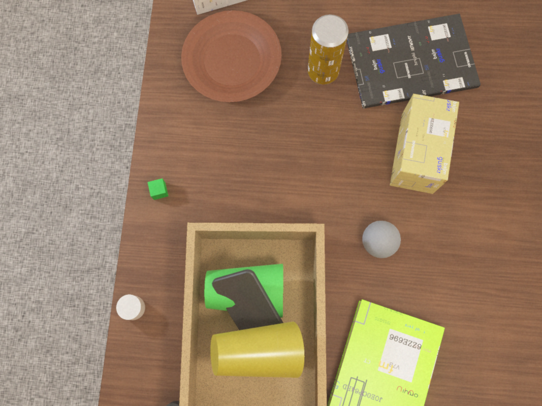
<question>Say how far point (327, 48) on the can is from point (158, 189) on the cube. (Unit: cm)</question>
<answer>33.7 cm</answer>
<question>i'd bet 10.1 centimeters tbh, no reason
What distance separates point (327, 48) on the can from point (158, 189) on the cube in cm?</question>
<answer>33.7 cm</answer>
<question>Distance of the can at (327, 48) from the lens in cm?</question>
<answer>82.4 cm</answer>
